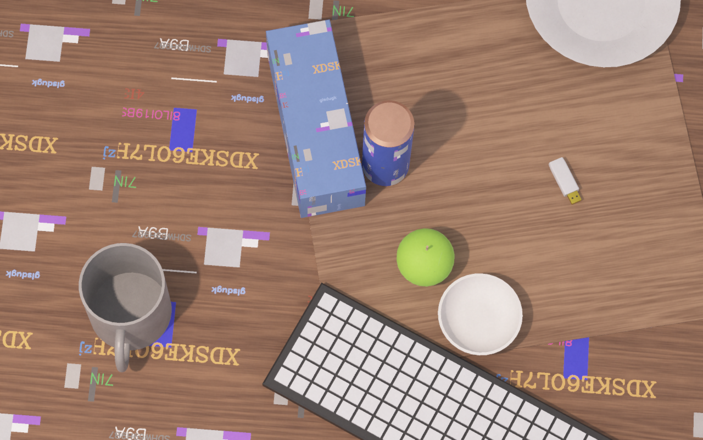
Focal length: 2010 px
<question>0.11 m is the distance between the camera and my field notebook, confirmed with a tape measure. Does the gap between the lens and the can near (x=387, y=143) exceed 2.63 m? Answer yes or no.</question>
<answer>no</answer>
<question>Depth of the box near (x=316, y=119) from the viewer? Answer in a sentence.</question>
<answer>I'd say 2.2 m.</answer>
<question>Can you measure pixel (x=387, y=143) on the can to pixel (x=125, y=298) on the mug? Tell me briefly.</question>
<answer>Looks like 0.34 m.</answer>
